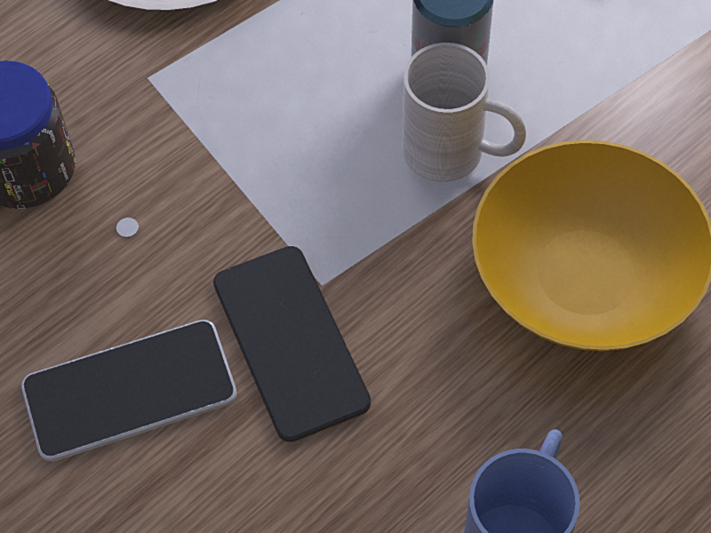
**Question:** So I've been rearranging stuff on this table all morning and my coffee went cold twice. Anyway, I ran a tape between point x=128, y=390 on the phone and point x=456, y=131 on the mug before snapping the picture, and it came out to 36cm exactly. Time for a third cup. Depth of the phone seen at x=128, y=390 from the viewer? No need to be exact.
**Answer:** about 127cm

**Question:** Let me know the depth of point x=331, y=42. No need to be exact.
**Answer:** about 145cm

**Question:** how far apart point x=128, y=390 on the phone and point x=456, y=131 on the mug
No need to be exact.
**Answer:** 36cm

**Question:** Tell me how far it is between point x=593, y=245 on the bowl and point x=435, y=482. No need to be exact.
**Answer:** about 27cm

